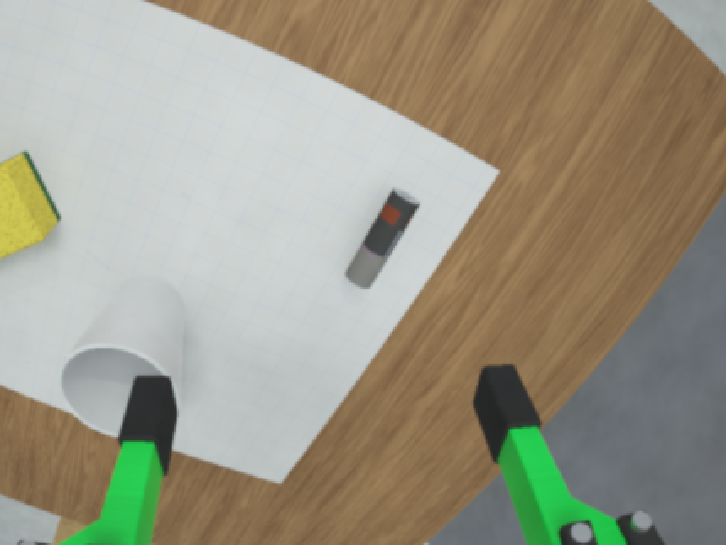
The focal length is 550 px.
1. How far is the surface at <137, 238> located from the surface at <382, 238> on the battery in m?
0.17
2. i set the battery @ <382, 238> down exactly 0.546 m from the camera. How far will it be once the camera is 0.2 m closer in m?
0.346
